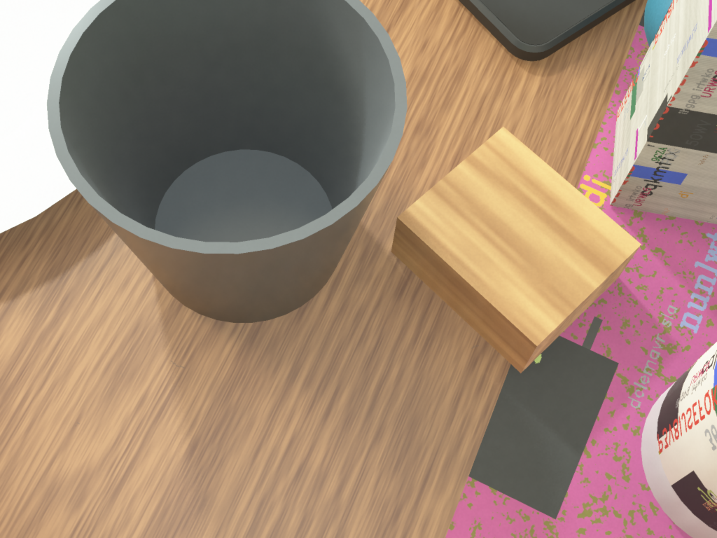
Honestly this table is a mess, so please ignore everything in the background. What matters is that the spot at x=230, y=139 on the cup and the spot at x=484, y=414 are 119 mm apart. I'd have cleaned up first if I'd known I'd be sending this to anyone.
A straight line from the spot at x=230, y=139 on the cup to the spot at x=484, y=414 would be 119 mm long.
